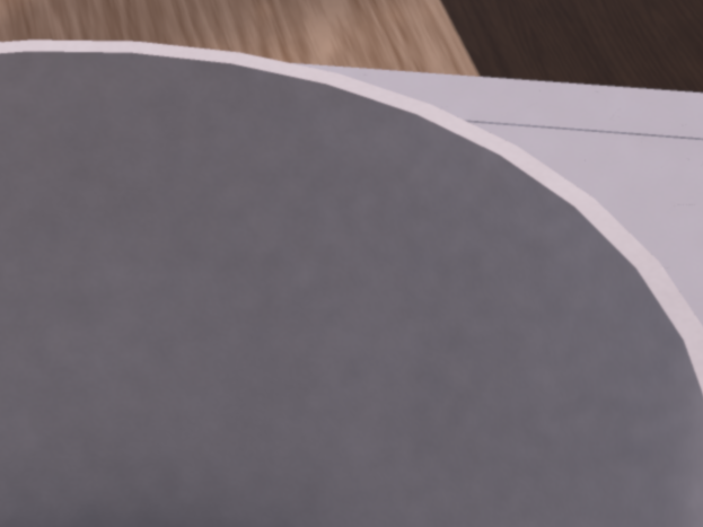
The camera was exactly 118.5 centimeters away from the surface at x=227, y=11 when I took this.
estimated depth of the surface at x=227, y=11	118.5 centimeters
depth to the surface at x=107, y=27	117.5 centimeters
